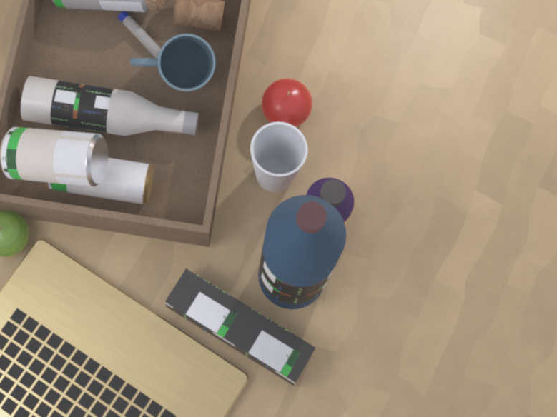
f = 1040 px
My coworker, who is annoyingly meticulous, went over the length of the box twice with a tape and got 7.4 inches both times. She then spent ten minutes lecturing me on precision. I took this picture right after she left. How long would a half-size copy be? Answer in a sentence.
That would be 3.7 inches.

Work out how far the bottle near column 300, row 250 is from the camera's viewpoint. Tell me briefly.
43 inches.

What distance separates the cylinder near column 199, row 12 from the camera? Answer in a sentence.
It's 55.9 inches away.

